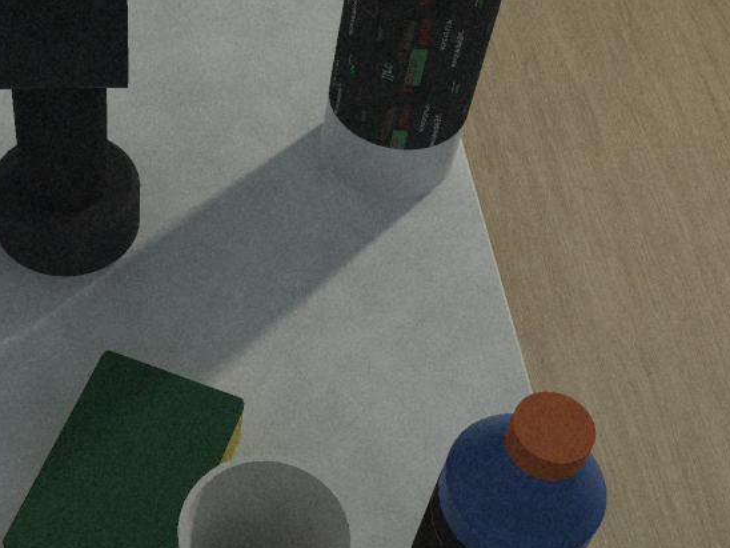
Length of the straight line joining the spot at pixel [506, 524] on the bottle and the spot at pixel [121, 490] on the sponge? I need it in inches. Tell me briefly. Roughly 6.7 inches.
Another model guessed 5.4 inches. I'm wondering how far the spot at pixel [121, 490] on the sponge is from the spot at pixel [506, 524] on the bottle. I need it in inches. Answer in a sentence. It's about 6.7 inches.
